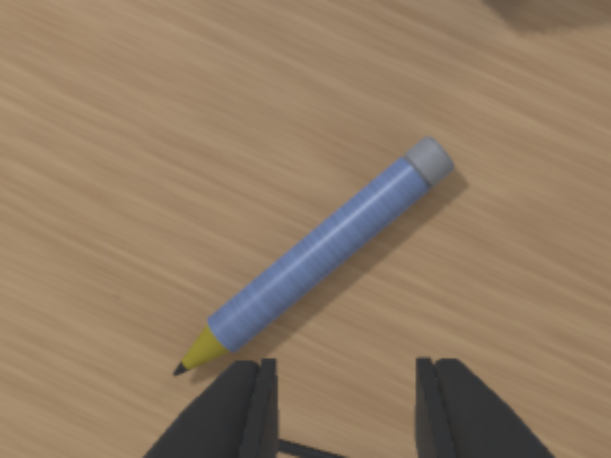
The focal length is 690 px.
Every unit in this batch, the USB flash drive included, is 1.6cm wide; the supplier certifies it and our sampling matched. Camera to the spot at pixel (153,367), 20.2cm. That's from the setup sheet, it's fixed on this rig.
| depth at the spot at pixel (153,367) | 20.2cm. |
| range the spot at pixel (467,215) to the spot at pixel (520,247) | 1.7cm. |
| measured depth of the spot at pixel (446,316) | 19.5cm. |
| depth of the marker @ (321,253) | 18.4cm. |
